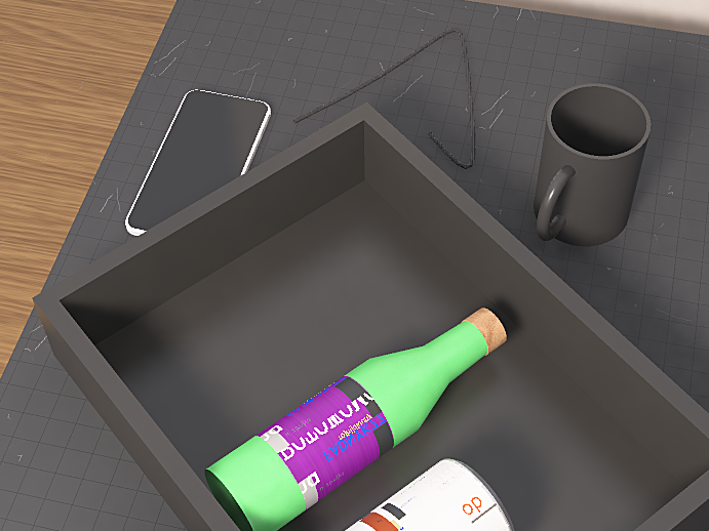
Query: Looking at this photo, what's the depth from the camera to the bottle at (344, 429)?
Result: About 0.852 m.
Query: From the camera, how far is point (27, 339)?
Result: About 0.971 m.
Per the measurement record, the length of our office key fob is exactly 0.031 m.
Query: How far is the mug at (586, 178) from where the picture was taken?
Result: About 0.949 m.
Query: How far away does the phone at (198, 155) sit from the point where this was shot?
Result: About 1.067 m.
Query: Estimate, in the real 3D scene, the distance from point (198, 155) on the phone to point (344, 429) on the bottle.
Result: About 0.318 m.
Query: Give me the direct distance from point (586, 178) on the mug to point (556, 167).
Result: About 0.025 m.
